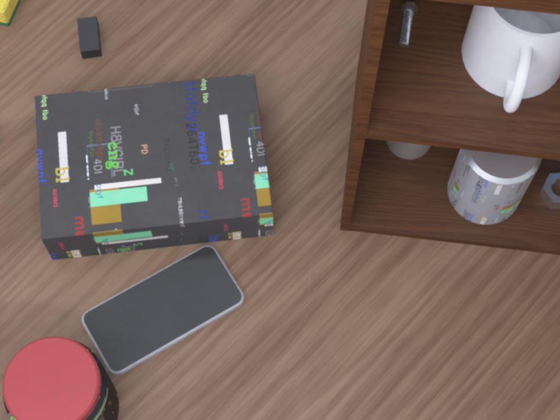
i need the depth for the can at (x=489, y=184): approx. 40.6in
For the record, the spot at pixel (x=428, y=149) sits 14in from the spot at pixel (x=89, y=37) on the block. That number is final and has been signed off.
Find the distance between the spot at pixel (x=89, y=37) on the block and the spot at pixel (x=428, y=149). 14in
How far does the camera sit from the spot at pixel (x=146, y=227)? approx. 39.4in
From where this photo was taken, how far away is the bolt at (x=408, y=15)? approx. 35.3in
